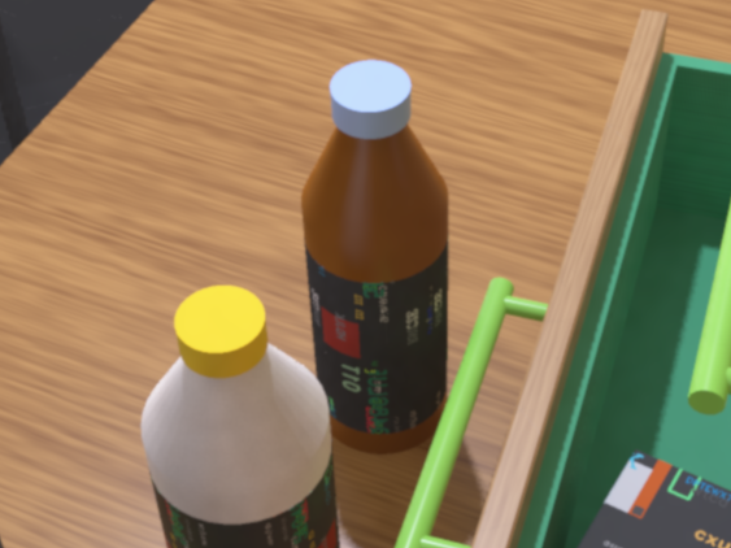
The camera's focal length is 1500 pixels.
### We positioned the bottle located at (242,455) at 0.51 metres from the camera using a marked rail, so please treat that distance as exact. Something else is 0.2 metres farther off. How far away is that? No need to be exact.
0.71 metres

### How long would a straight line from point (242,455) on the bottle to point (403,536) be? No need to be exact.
0.08 metres

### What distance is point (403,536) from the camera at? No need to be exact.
0.56 metres

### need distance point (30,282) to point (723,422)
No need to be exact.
0.35 metres

